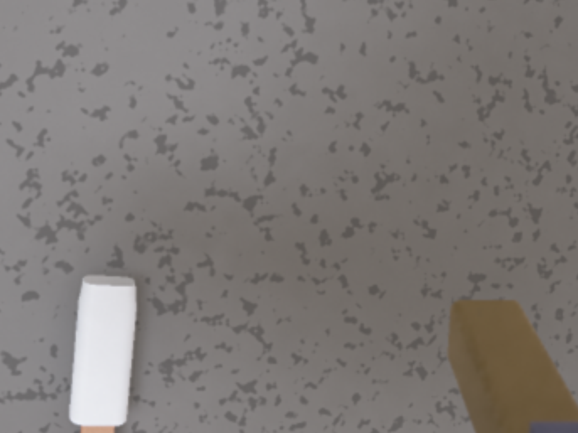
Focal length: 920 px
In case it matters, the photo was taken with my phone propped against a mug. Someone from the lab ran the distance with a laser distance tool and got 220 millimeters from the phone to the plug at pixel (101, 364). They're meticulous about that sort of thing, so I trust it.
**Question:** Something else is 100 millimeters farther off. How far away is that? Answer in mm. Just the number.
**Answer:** 320

